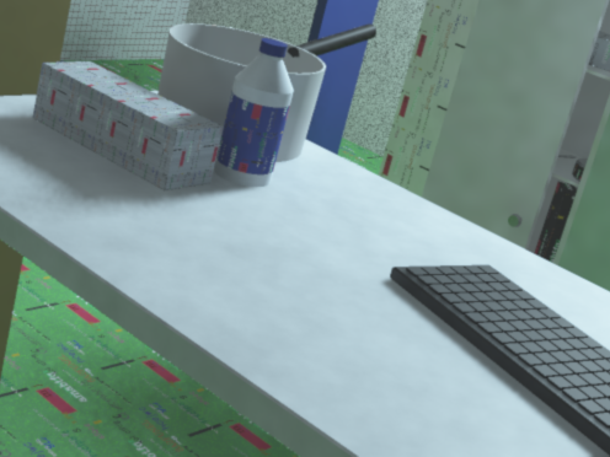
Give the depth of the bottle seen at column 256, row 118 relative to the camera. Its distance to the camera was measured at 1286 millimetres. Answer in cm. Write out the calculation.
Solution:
Distance: about 128.6 cm (as stated)
There's nothing to calculate: the depth is 128.6 cm.
